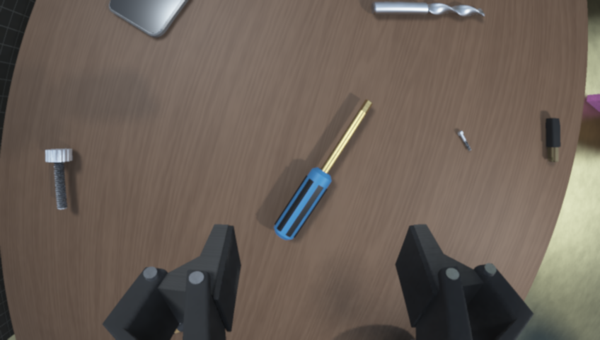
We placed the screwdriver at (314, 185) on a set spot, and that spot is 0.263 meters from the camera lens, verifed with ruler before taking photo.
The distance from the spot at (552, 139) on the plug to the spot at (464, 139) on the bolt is 0.129 meters.
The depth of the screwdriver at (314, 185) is 0.263 meters.
